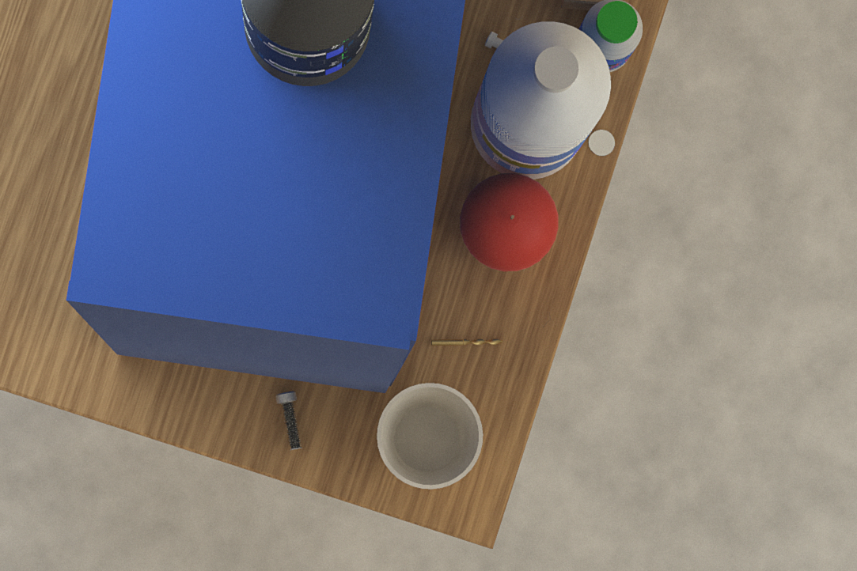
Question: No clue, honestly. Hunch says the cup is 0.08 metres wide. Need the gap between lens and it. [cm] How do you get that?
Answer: Actual span ≈ 7.8 cm
Edges: (392, 473), (467, 398)
Span in the image = √((467 - 392)² + (473 - 398)²) = 106 px
Focal length ≈ 3530 px
Depth = focal length × actual span / span in the image = 3530 × 7.8 / 106 = 259.8 cm
